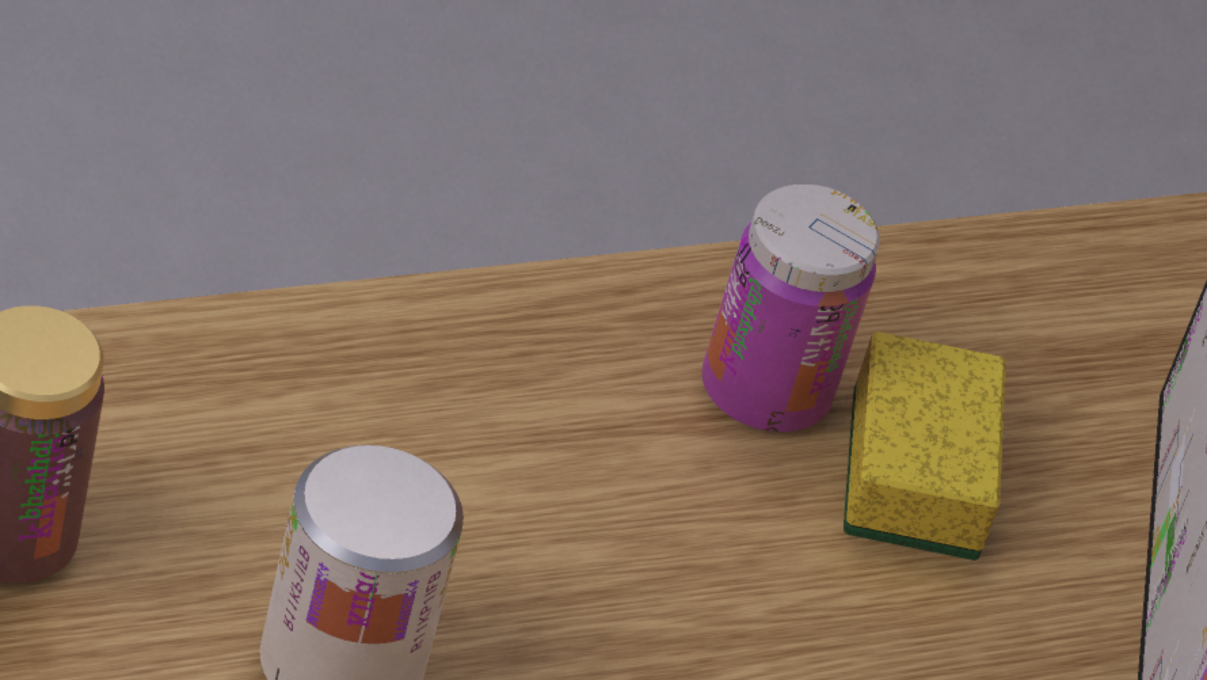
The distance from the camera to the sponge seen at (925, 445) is 2.24 metres.
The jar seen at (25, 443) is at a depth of 2.07 metres.
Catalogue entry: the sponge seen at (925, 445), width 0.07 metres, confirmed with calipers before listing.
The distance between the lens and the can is 2.01 metres.
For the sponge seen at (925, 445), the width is 0.07 metres.
